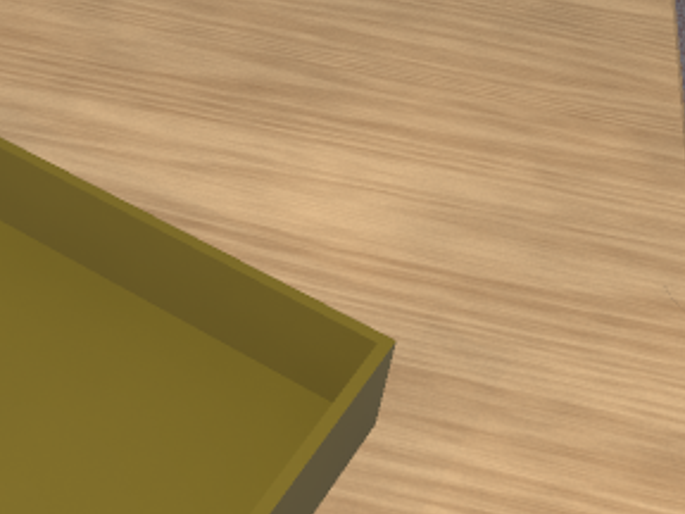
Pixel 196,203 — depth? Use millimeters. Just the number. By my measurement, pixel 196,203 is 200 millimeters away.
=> 200
